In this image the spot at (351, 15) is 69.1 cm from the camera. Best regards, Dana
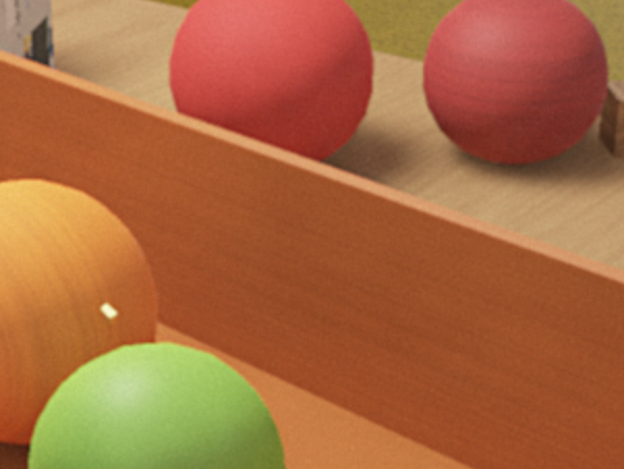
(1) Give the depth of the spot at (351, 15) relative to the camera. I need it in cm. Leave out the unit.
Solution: 69.1
